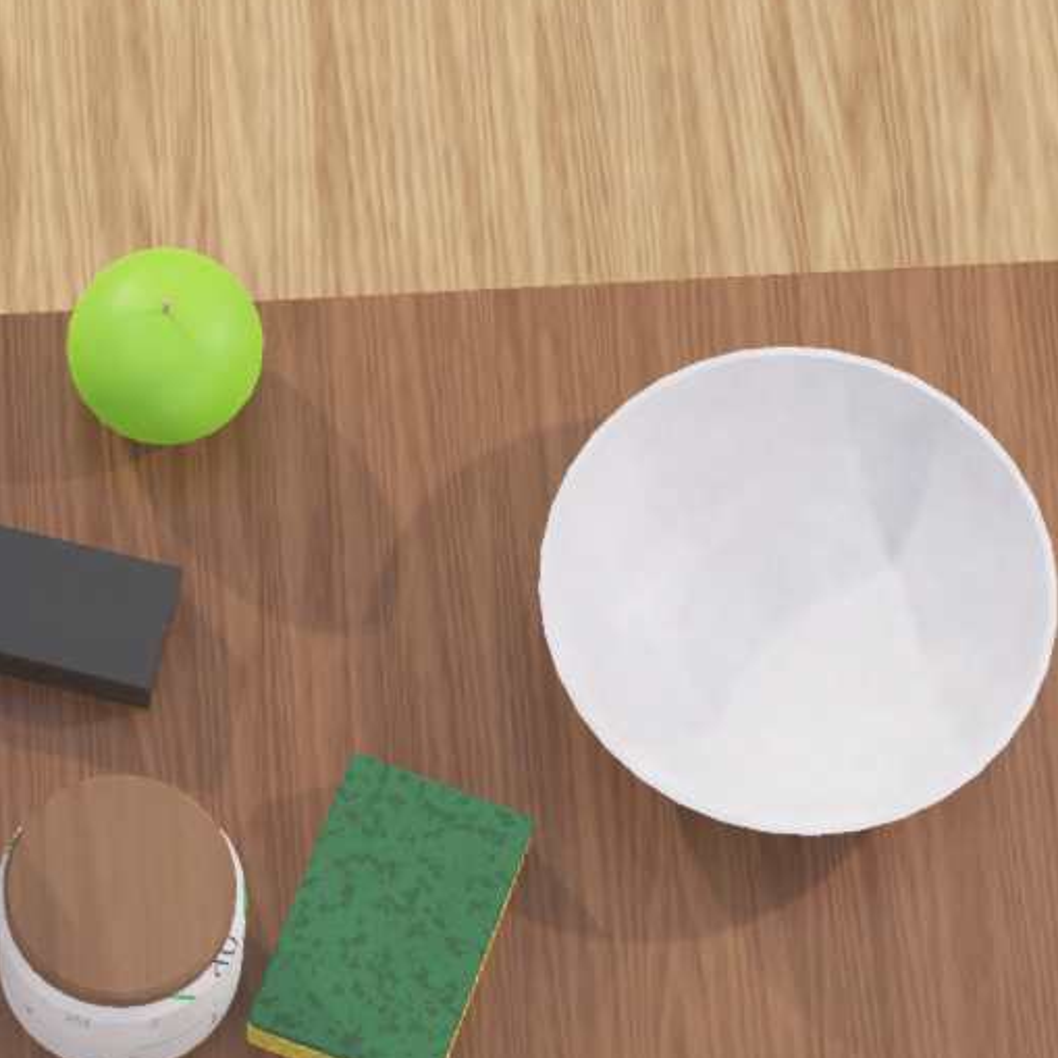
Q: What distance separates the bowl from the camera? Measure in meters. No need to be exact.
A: 2 m
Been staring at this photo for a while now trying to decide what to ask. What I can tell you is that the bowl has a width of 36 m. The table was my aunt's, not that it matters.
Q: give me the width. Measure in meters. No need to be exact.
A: I think there's been a mix-up: it looks like 0.2 m, not 36 m.
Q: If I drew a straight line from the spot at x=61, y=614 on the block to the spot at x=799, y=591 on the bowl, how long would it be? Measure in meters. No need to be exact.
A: 0.3 m
